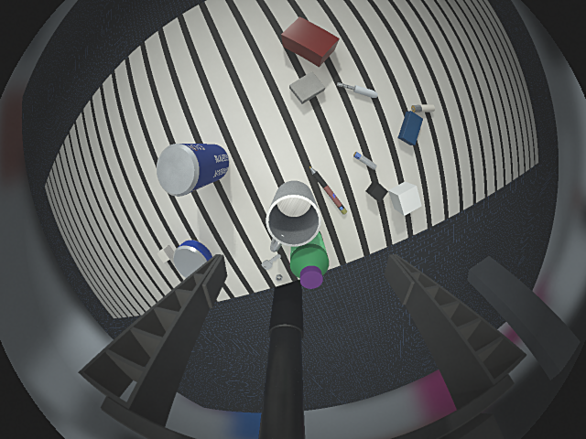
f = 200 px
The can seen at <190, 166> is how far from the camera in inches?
The can seen at <190, 166> has a depth from the camera of 7.9 in.

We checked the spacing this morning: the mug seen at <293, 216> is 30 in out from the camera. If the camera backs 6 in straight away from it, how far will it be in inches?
It works out to 36 in.

